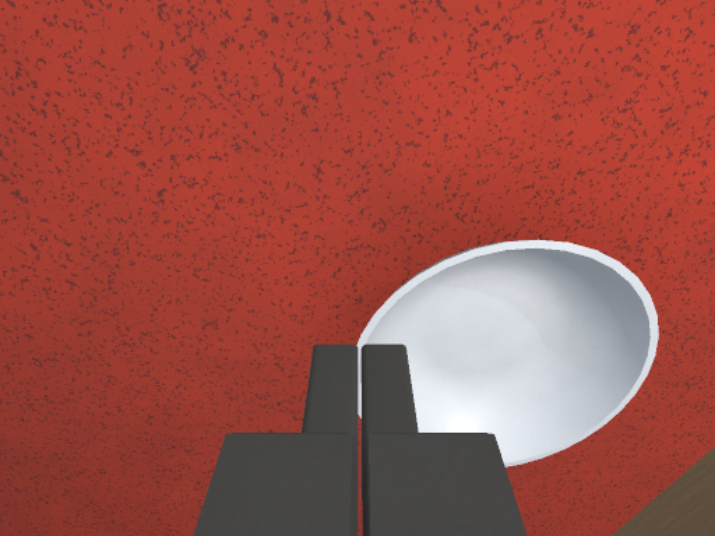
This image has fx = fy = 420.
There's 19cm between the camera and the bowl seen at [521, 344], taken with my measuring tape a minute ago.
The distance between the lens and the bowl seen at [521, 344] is 19cm.
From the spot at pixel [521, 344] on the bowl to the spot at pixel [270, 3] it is 16.5cm.
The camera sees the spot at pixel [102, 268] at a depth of 16.7cm.
